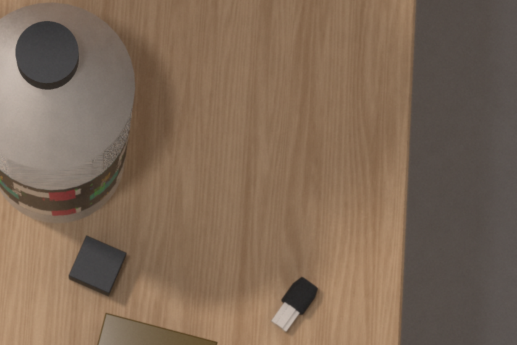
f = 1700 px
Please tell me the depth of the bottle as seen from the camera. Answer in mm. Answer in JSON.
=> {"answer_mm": 838}
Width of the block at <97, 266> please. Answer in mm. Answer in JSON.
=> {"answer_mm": 28}
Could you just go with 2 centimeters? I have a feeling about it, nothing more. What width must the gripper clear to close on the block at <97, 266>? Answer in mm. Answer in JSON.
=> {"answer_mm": 28}
